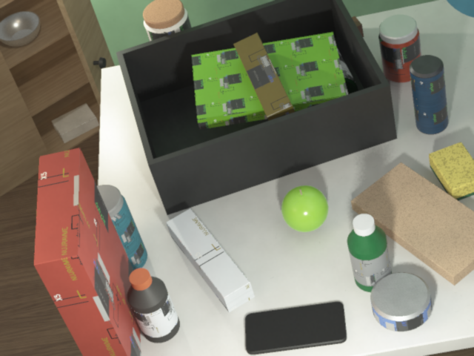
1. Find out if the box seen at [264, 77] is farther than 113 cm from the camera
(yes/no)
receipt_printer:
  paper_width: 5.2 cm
Yes
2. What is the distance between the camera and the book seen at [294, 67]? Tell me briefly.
Its depth is about 181 cm.
